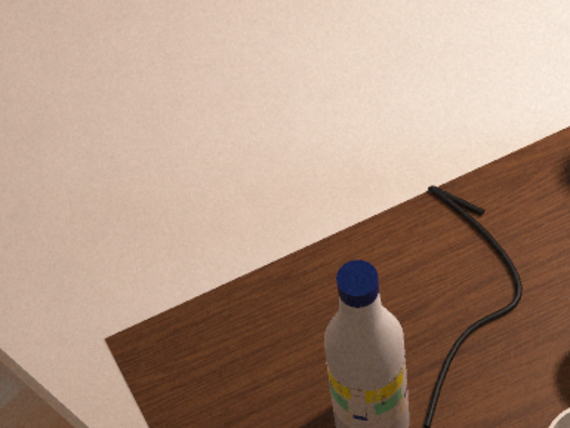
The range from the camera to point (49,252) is 188 centimeters.
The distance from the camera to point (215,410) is 179 centimeters.
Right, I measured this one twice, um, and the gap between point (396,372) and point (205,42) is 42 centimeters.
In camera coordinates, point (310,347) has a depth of 169 centimeters.
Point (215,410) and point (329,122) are 27 centimeters apart.
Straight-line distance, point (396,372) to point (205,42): 42 centimeters.
